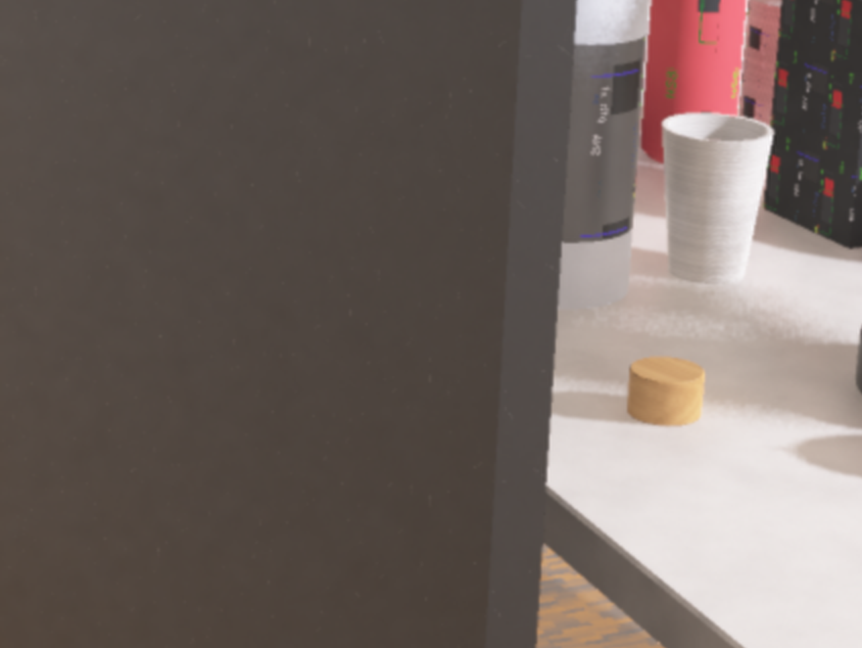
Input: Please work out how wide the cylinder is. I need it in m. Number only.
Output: 0.04
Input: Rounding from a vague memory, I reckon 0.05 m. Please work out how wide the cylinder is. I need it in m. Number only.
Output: 0.04
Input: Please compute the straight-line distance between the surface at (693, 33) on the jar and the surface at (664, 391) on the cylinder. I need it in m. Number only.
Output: 0.49
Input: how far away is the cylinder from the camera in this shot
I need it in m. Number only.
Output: 1.27
